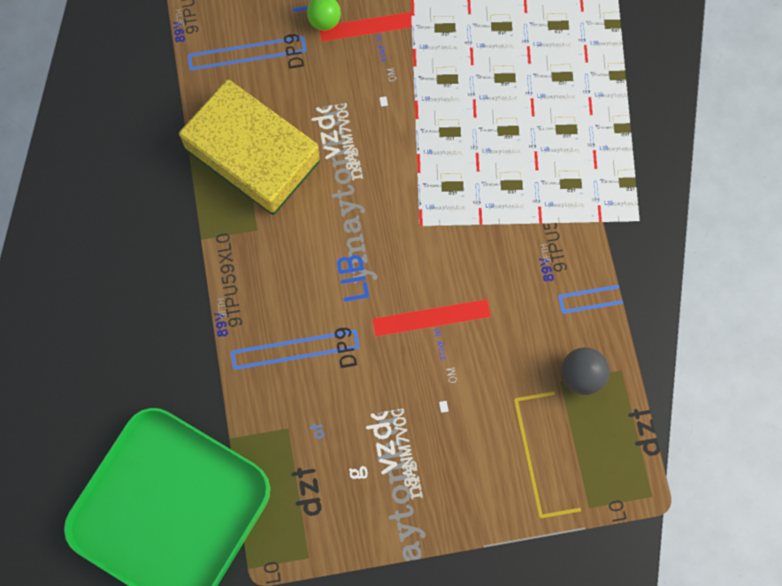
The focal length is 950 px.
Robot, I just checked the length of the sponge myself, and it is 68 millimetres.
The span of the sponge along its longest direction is 68 millimetres.
